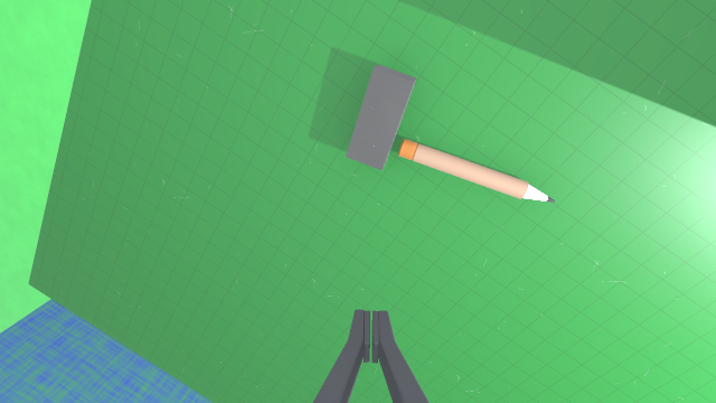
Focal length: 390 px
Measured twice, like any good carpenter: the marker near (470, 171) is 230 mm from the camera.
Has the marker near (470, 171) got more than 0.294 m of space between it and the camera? no
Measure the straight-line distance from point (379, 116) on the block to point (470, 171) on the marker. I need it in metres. 0.062 m
